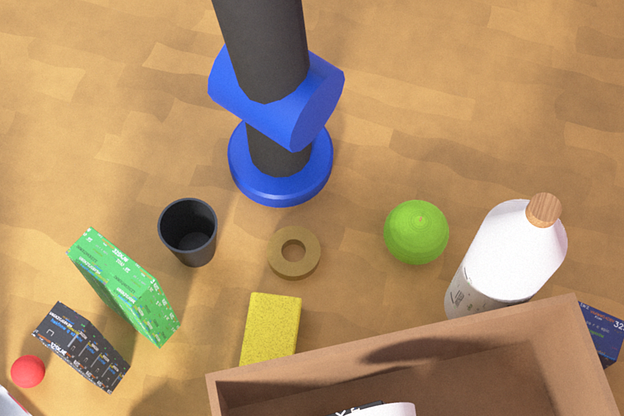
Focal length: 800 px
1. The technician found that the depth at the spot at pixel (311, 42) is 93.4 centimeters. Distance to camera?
93.4 centimeters
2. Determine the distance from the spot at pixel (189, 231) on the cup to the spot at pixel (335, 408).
23.4 centimeters
